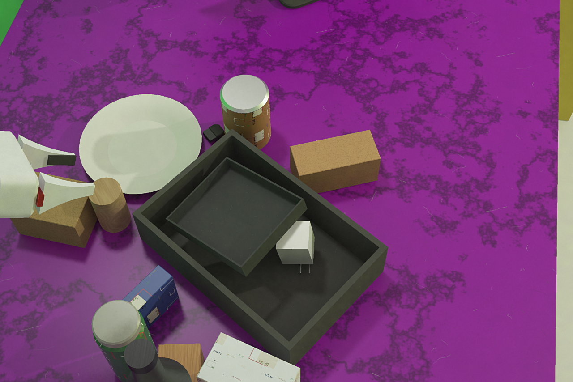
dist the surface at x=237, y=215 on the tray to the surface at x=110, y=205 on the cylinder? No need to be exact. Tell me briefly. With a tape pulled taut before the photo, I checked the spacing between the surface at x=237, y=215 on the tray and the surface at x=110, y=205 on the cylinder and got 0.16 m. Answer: According to the information above, 0.16 m.
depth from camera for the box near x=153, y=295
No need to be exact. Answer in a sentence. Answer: The depth is 0.92 m.
